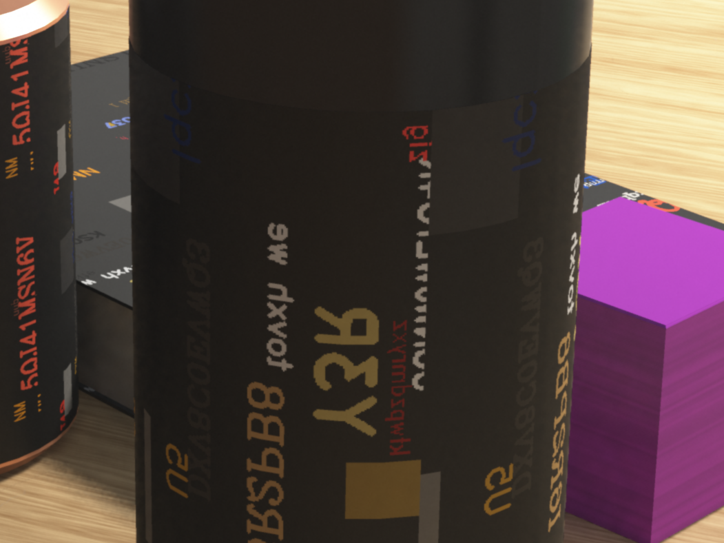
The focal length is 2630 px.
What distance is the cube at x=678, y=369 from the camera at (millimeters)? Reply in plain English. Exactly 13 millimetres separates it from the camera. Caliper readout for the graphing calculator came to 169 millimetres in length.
It looks closer to 570 millimetres, so I'd double-check that 13 millimetres.
